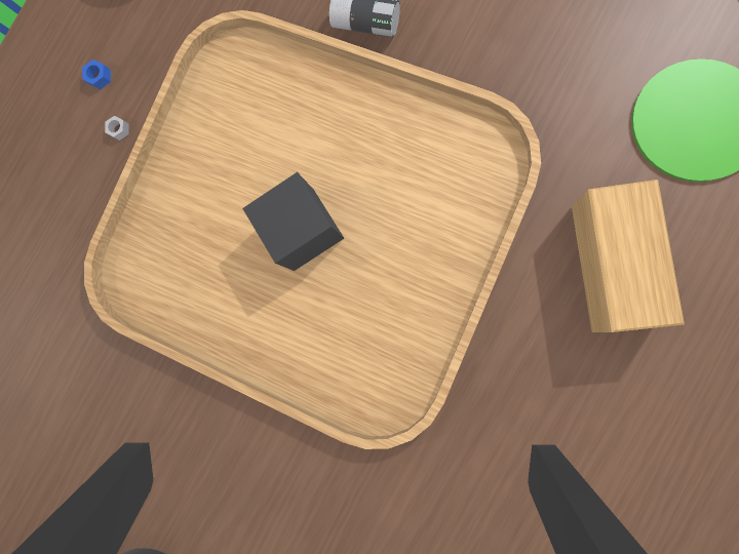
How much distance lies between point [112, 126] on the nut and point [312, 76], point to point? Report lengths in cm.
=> About 17.5 cm
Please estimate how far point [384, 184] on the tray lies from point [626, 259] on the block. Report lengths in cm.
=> About 17.8 cm
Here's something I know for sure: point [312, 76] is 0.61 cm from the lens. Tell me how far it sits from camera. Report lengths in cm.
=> Roughly 42.7 cm. The 0.61 cm figure must have the wrong number or unit.
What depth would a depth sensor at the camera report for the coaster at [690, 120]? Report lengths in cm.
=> About 37.9 cm
